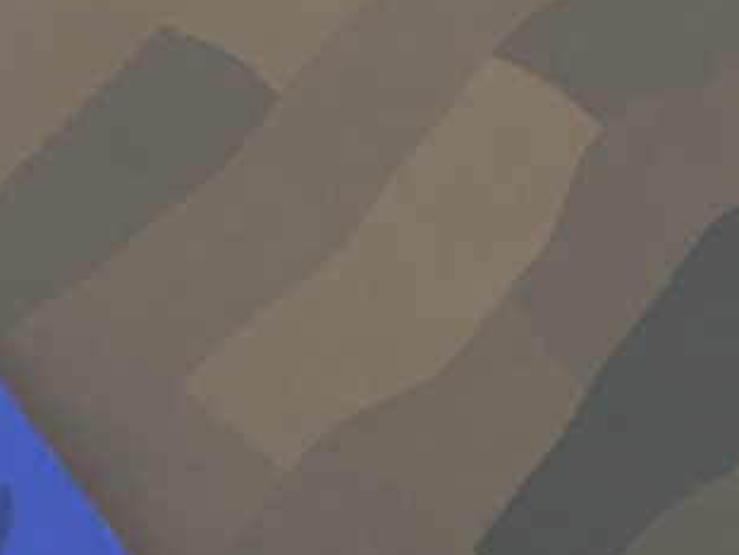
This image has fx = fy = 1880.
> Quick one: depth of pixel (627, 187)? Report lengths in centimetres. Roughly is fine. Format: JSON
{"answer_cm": 29}
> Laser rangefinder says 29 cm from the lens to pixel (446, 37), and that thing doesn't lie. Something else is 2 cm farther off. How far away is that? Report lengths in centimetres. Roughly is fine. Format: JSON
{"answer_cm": 31}
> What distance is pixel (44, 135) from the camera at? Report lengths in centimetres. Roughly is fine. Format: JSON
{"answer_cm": 28}
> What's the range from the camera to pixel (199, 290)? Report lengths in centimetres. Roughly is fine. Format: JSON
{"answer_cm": 28}
